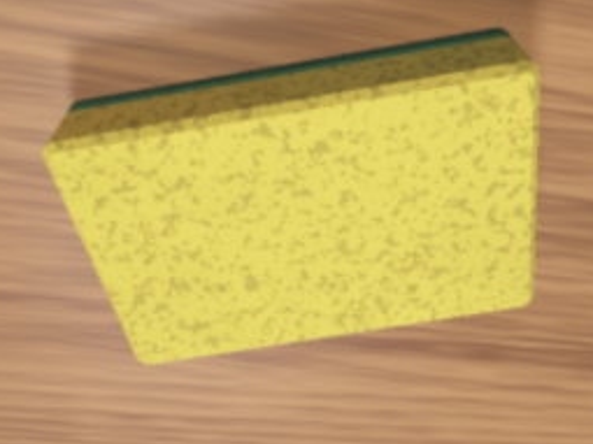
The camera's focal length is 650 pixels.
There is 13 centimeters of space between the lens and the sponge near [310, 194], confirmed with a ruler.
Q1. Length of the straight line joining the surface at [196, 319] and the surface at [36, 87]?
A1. I get 6.1 centimeters.

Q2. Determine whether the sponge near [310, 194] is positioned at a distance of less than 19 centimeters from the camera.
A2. Yes.

